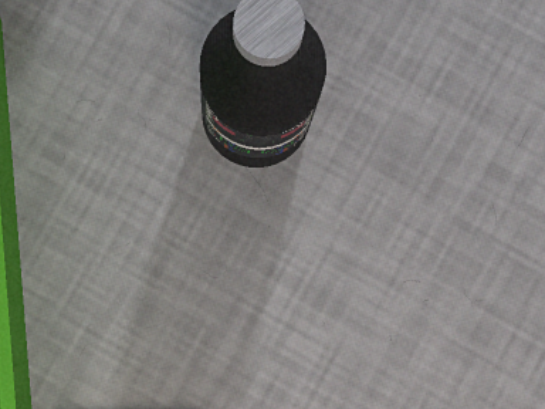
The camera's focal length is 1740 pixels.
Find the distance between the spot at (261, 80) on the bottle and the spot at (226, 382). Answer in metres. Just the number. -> 0.227
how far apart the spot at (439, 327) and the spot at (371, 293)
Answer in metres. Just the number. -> 0.041
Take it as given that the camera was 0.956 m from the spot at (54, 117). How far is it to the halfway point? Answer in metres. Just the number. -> 0.478
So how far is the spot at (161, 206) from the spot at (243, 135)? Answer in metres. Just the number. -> 0.119
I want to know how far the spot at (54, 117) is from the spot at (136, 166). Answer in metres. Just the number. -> 0.053
